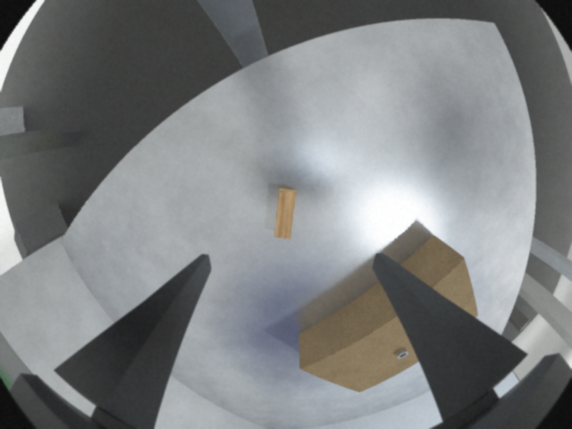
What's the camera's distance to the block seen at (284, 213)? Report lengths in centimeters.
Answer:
approximately 21 cm
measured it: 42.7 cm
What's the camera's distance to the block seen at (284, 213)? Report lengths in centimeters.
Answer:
42.7 cm
